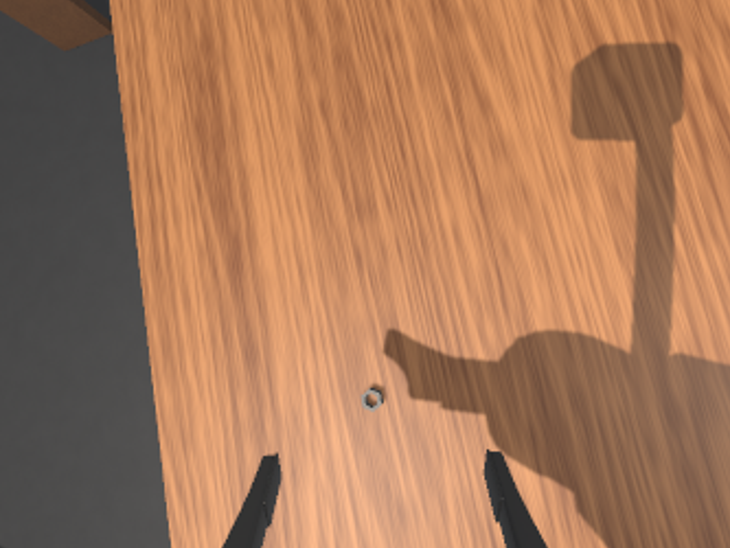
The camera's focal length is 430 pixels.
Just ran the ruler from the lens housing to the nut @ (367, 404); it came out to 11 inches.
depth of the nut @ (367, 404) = 11 inches
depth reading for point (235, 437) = 12 inches
